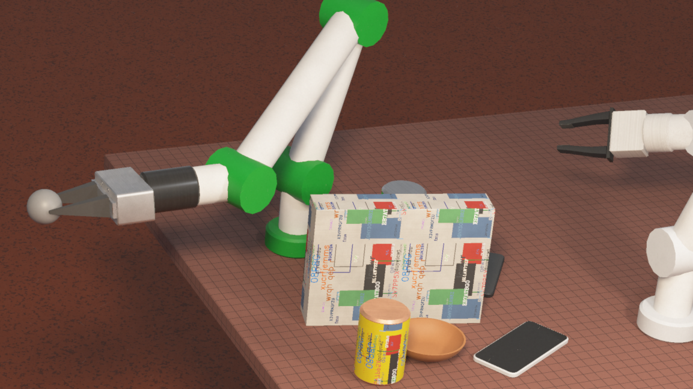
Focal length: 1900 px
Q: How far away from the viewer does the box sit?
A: The camera sees the box at a depth of 2.88 m.
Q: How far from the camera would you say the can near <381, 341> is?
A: The camera is separated from the can near <381, 341> by 2.73 m.
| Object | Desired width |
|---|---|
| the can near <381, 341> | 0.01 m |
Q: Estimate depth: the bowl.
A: The z-distance from the camera to the bowl is 2.89 m.
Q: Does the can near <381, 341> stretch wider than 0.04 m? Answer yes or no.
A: yes
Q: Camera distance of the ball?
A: Seen from the camera, the ball lies at a depth of 2.68 m.
